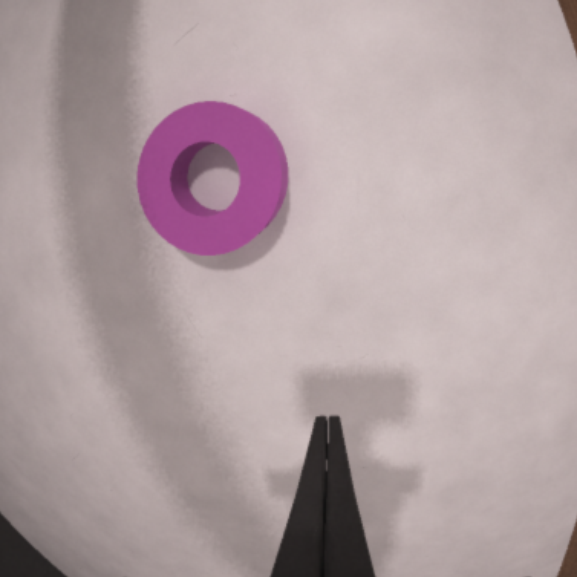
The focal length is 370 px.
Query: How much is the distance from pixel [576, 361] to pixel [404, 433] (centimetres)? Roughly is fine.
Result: Roughly 12 cm
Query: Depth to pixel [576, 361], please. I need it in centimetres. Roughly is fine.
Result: Roughly 17 cm
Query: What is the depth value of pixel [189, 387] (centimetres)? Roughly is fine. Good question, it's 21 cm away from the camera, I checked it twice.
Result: 21 cm
